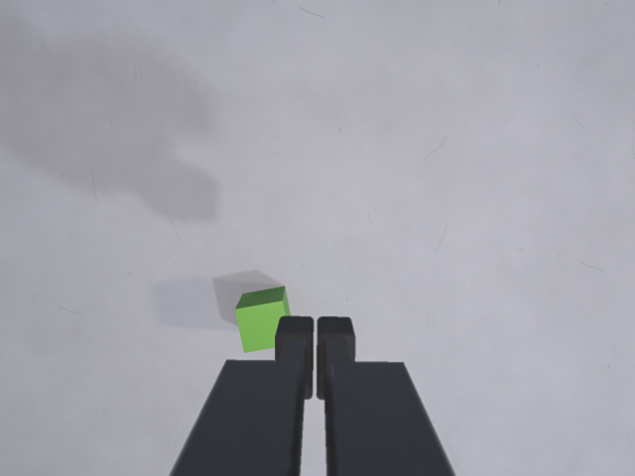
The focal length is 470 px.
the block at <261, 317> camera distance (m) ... 0.238
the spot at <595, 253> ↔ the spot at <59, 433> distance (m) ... 0.326
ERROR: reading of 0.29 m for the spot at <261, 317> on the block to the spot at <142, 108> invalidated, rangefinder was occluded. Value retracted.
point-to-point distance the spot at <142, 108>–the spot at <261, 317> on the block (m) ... 0.127
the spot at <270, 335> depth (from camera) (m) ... 0.239
